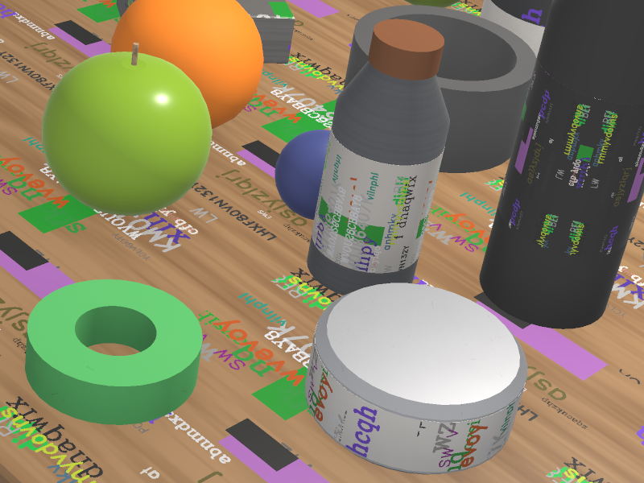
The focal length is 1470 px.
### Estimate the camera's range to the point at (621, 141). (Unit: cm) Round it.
61cm

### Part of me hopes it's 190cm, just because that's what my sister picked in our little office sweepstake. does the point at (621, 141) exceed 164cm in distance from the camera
no

